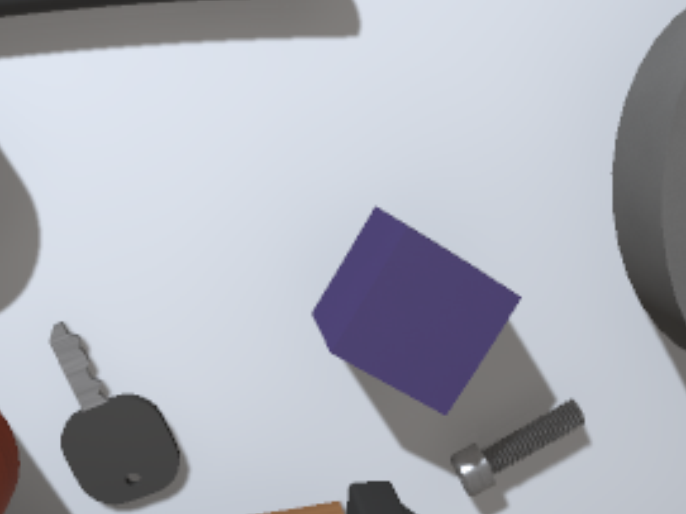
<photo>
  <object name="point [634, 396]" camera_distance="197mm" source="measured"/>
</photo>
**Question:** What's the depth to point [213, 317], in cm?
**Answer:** The z-distance from the camera to point [213, 317] is 17.3 cm.

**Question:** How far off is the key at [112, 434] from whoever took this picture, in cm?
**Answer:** Measured from the camera, the key at [112, 434] is 17.1 cm away.

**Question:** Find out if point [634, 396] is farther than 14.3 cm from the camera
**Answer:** Yes.

